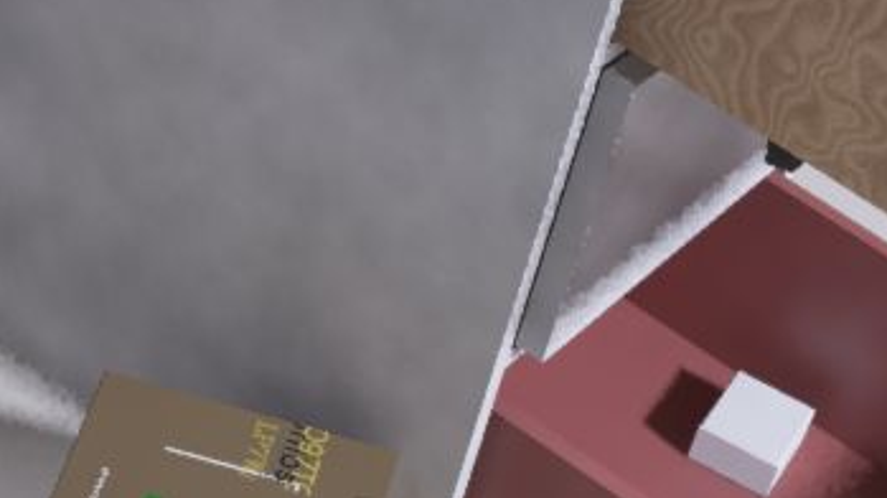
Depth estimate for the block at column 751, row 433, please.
About 1121 millimeters
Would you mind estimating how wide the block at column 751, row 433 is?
About 39 millimeters
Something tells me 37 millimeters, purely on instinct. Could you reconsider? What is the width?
About 39 millimeters
